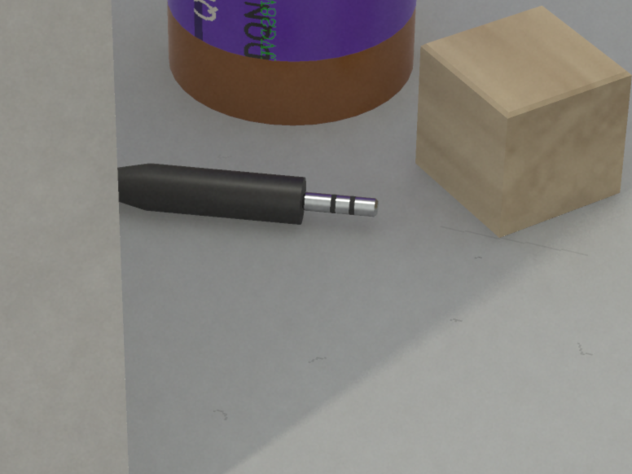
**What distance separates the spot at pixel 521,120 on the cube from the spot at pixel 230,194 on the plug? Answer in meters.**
0.056

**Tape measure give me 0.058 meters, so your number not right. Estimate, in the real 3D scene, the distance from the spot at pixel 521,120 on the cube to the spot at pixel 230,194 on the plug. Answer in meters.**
0.058

